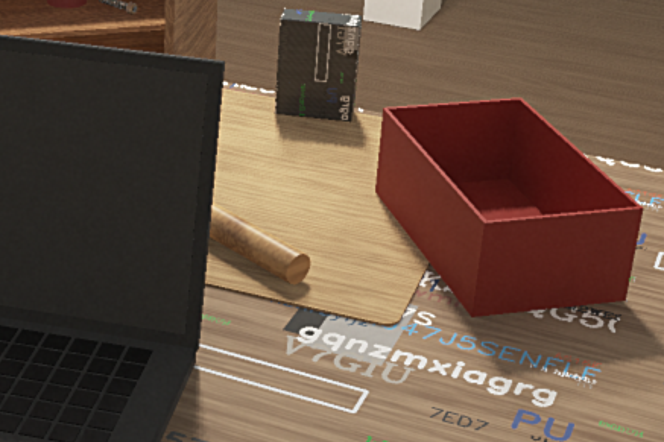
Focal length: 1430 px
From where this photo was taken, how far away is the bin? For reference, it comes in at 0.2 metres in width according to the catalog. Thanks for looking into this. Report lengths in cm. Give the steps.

Real size = 20.0 cm (from the question)
Opposite edges: (392, 215), (629, 197)
Apparent size = sqrt((629 - 392)**2 + (215 - 197)**2) = 238 px
Distance = focal length * real size / apparent size = 1430 * 20.0 / 238 = 120.2 cm
